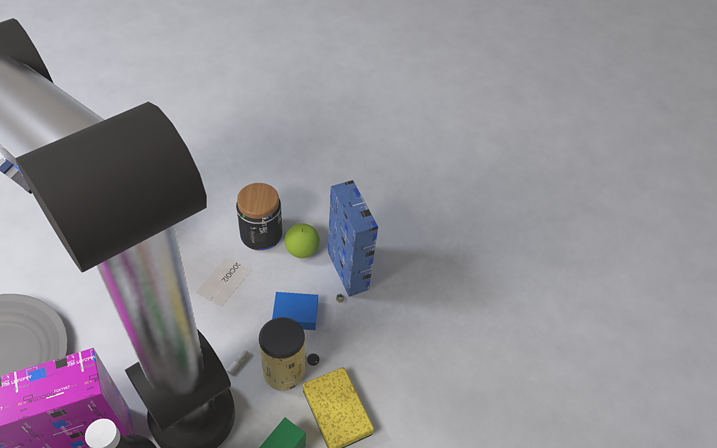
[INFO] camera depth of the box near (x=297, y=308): 1.05 m
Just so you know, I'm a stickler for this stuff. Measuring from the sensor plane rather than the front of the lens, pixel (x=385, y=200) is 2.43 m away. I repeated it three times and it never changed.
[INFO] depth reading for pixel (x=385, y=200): 2.43 m
